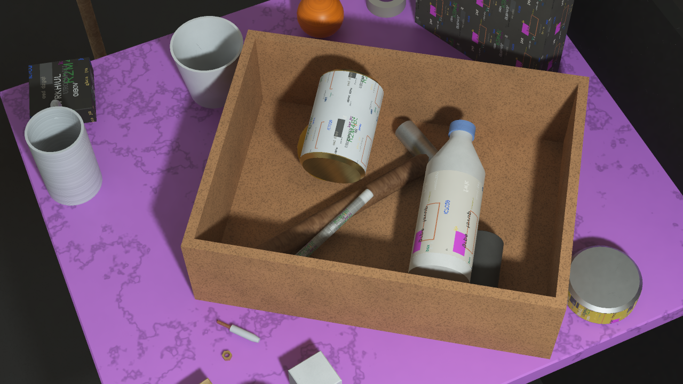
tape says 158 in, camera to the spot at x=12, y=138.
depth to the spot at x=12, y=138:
158 in
